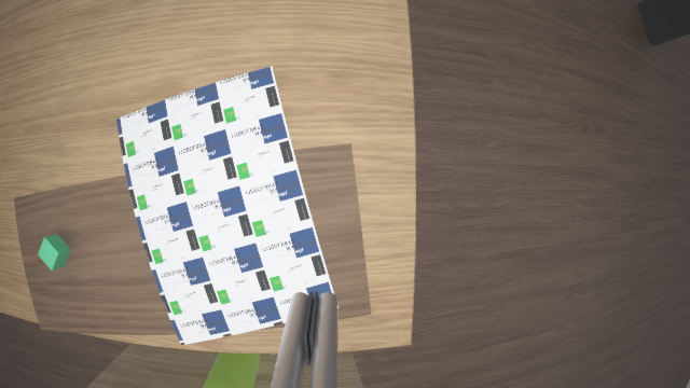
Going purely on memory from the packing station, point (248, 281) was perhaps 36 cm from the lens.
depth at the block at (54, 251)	29 cm
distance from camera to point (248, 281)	35 cm
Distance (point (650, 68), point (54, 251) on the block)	300 cm
